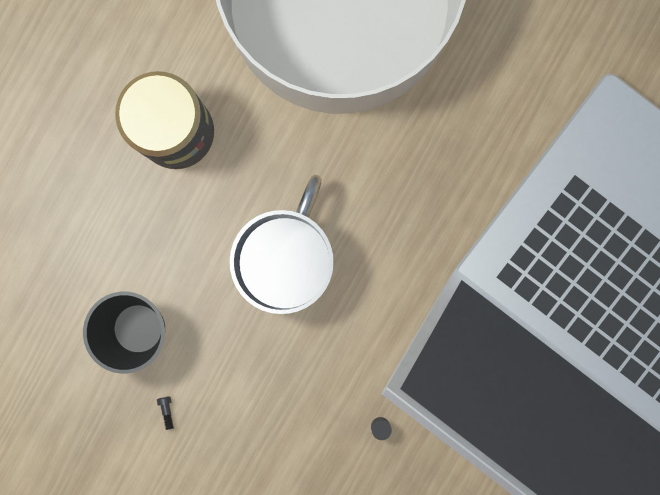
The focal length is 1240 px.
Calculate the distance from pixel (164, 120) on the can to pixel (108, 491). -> around 33.5 centimetres
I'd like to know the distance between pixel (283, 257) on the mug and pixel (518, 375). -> around 22.6 centimetres
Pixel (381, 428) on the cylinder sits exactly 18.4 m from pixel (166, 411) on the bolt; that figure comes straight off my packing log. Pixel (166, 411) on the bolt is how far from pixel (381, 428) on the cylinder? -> About 18.4 centimetres, going by the photo. Is 18.4 m a typo?
